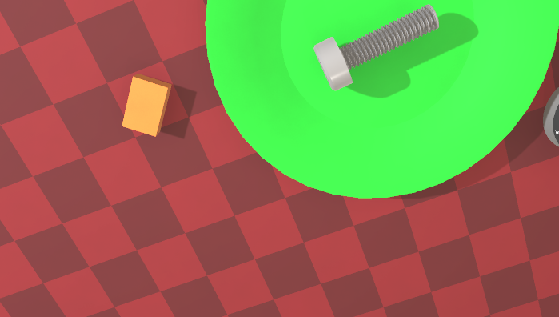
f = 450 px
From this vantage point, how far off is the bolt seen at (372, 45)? The depth is 0.33 metres.
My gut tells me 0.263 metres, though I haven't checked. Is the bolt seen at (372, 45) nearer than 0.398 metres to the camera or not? Yes
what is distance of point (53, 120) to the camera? Around 0.38 metres.
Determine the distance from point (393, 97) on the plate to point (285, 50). I'd say 0.097 metres.
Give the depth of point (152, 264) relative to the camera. Estimated at 0.428 metres.
